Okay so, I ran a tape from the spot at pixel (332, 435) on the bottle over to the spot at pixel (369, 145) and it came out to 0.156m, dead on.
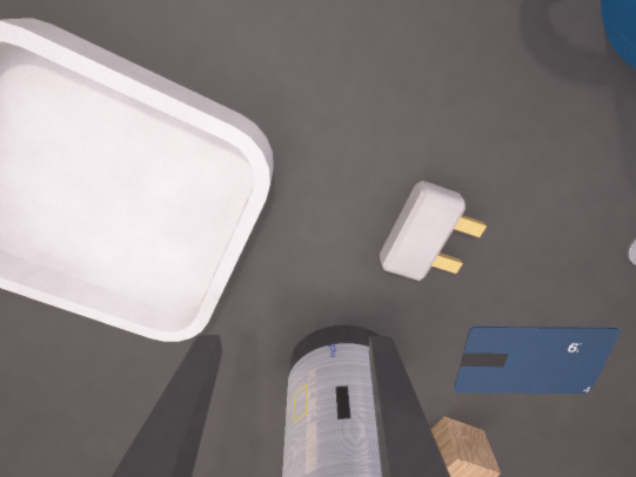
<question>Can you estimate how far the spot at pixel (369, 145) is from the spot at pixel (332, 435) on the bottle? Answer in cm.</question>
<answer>15.6 centimeters</answer>
